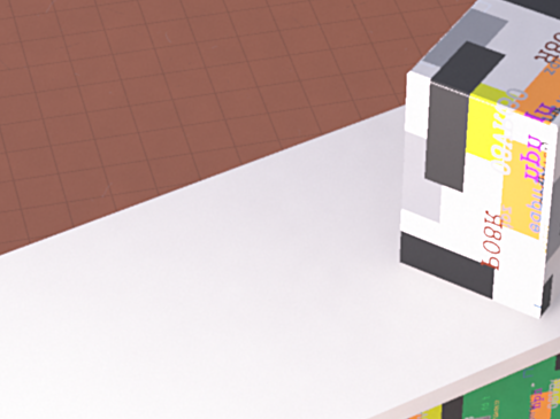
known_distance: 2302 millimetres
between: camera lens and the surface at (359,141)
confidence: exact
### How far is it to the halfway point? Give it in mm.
1151 millimetres.

